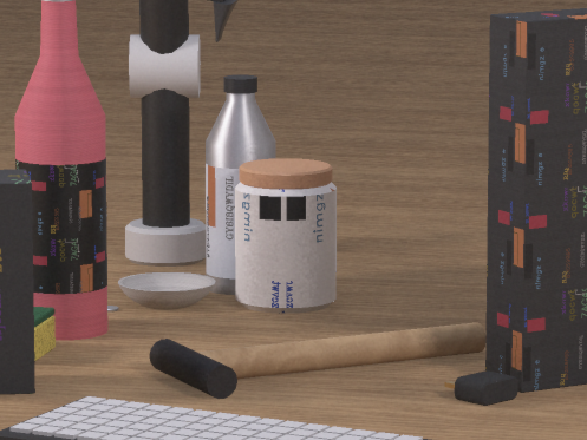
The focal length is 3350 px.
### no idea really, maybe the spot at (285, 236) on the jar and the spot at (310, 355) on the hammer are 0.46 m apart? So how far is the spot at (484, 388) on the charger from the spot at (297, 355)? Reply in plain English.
Straight line: 0.18 m.

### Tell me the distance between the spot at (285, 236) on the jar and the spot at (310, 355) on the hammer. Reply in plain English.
I get 0.24 m.

